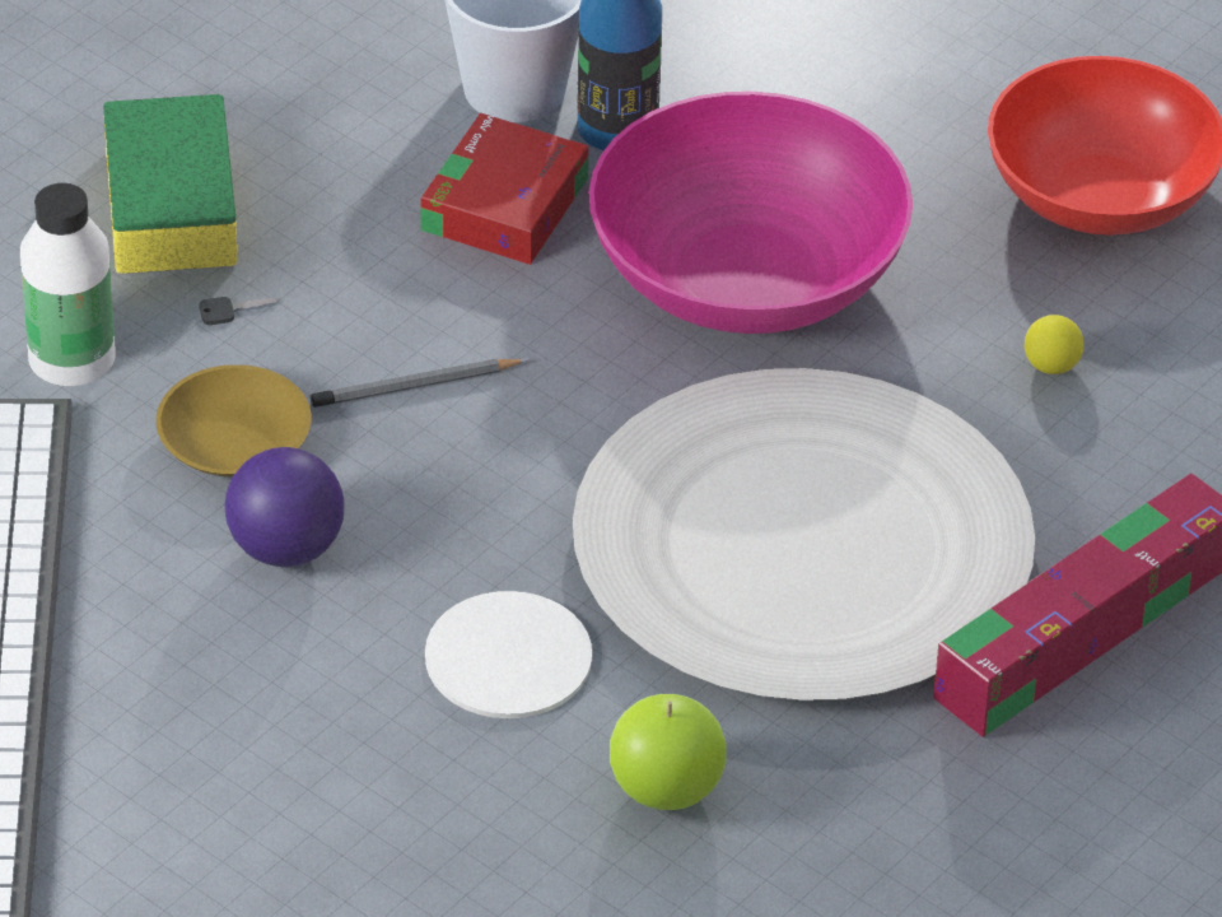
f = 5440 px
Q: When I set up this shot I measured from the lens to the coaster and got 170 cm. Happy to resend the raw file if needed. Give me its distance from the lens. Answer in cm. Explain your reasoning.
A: Distance from the camera = 170.0 cm (given)
So the depth is 170.0 cm.
